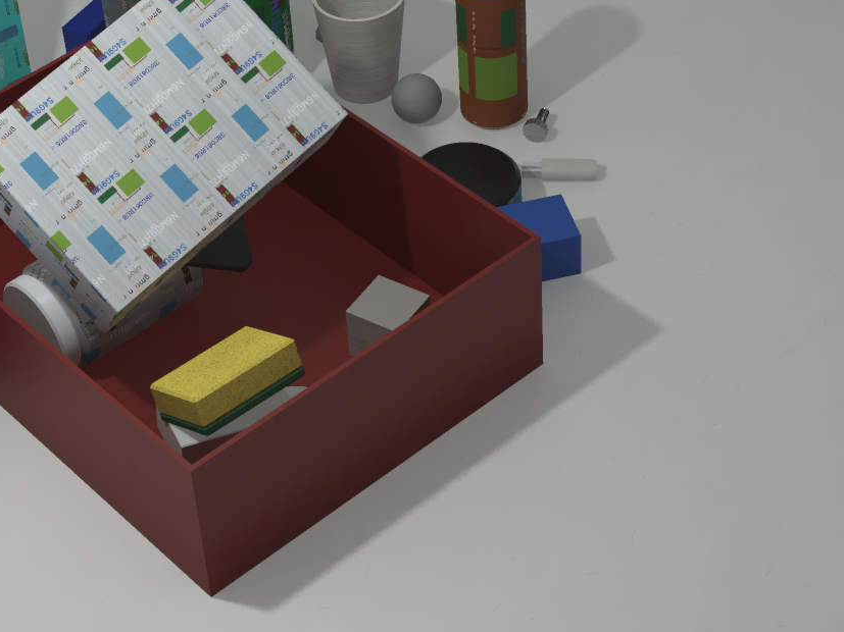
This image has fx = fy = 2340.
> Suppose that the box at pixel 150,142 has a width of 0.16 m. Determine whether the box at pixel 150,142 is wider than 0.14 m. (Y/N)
Y.
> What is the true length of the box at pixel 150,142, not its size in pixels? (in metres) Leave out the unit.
0.23
